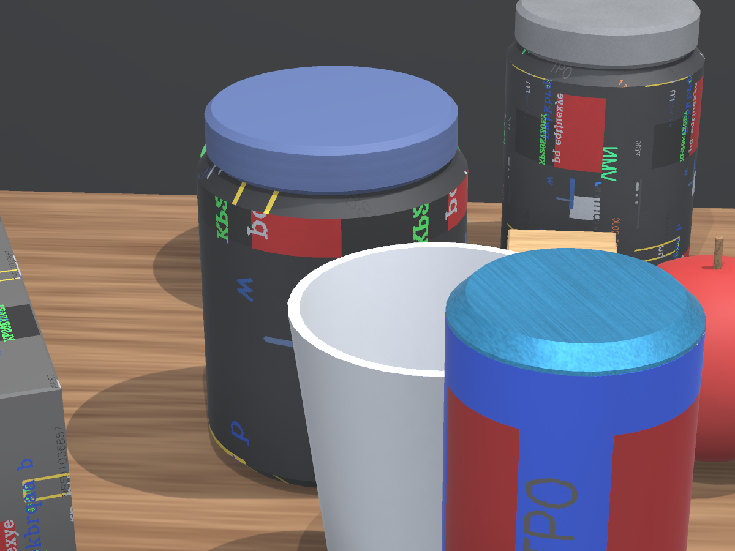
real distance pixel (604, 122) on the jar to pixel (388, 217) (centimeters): 15
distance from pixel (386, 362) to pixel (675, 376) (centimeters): 15.2
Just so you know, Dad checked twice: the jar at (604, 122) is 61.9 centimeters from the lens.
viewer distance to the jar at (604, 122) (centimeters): 61.9
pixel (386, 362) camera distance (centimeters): 48.2
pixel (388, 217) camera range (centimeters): 49.6
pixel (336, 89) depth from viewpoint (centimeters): 53.3
